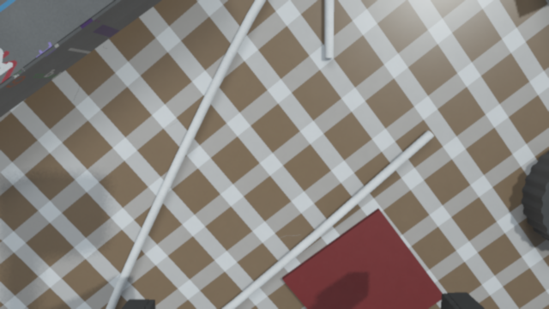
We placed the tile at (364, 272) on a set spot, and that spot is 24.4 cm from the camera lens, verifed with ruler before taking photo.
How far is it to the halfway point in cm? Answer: 12.2 cm
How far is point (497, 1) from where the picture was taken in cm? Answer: roughly 21.7 cm
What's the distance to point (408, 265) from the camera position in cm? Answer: roughly 24.4 cm
